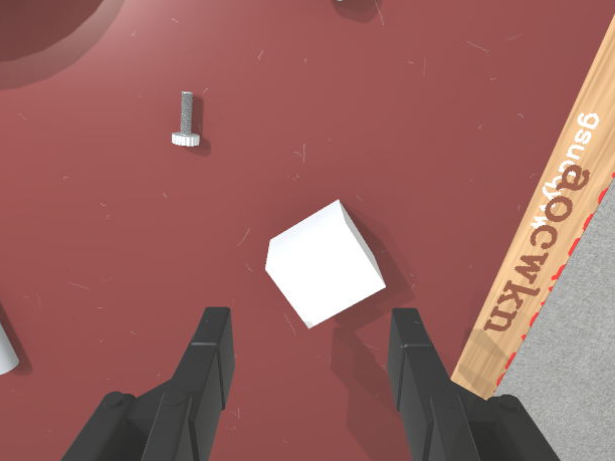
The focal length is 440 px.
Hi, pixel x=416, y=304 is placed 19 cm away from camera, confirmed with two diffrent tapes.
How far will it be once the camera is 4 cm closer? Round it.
15 cm

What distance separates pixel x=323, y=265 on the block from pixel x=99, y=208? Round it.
9 cm

